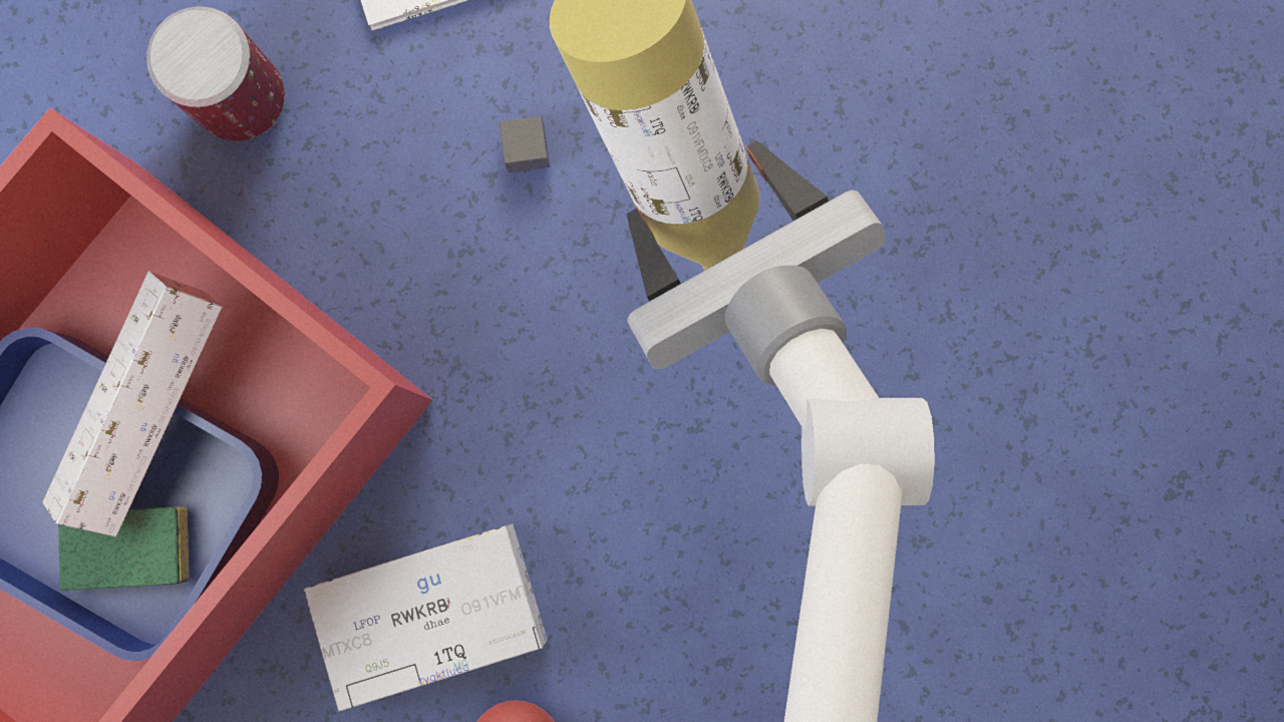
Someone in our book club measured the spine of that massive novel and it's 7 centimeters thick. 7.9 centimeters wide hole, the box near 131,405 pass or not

yes

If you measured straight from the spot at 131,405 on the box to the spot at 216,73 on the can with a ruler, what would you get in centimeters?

roughly 24.5 centimeters

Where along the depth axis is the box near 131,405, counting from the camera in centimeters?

roughly 99.4 centimeters

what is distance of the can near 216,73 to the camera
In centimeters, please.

roughly 100.2 centimeters

